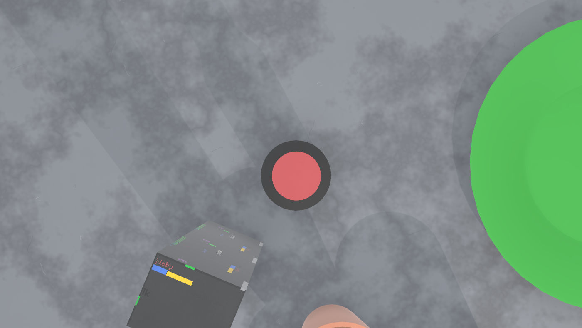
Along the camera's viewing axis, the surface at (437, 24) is 47.5 centimetres out.
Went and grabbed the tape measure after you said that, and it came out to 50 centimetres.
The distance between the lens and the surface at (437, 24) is 50 centimetres.
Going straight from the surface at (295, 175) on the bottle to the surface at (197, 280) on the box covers 11.1 centimetres.
